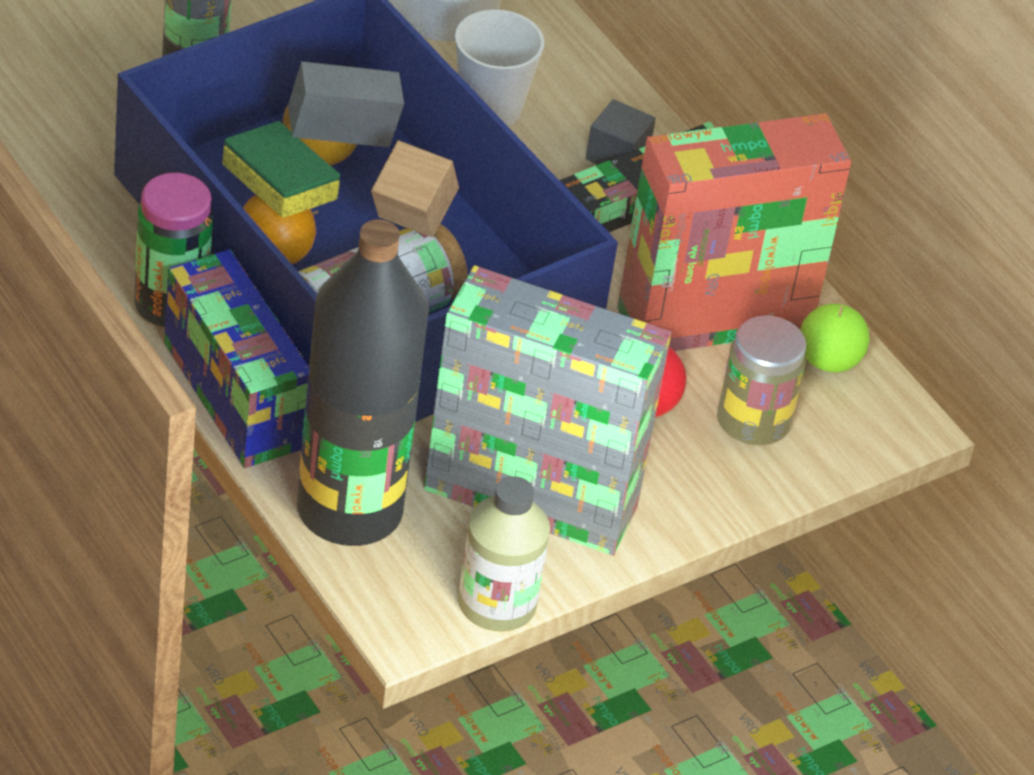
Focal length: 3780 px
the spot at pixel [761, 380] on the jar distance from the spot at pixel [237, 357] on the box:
0.43 meters.
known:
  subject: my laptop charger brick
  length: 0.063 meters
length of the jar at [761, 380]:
0.11 meters.
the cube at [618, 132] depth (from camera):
3.37 meters.
